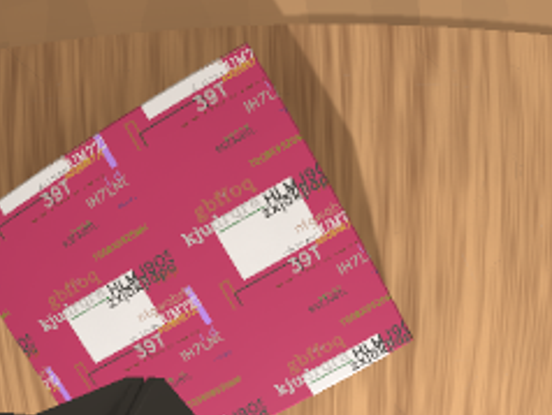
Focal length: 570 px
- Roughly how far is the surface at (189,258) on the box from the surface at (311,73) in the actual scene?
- 93 millimeters.
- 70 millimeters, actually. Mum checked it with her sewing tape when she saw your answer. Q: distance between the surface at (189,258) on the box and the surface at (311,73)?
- 70 millimeters.
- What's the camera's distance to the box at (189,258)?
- 148 millimeters.
